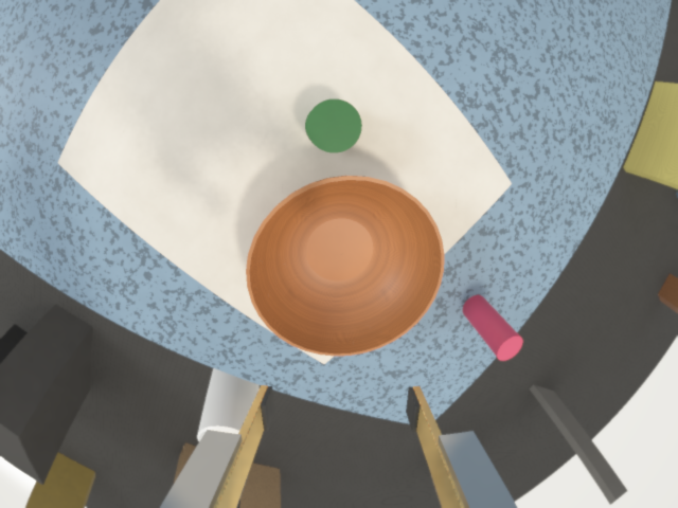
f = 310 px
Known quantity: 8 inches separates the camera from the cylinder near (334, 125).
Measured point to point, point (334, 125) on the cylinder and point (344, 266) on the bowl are 5 inches apart.
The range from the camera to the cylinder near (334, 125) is 8 inches.
